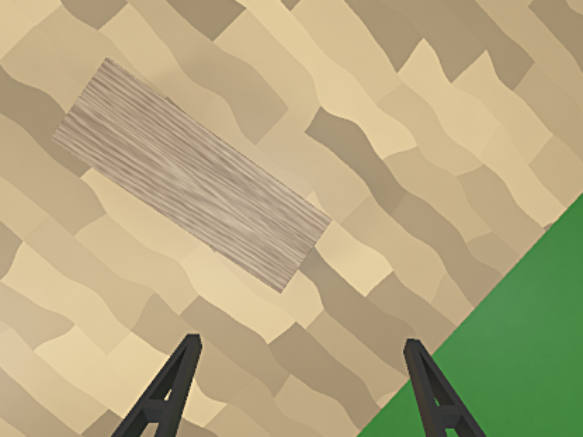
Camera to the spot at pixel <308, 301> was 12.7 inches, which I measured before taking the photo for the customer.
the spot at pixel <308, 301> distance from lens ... 12.7 inches
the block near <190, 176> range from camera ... 10.4 inches
